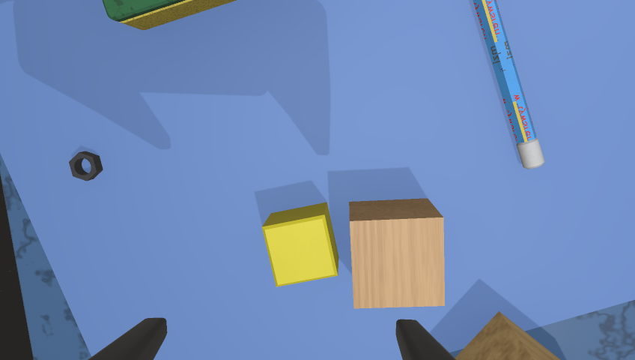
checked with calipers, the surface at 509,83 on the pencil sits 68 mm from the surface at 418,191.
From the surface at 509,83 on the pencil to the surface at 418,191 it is 68 mm.
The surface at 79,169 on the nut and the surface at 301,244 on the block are 128 mm apart.
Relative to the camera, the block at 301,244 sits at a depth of 222 mm.
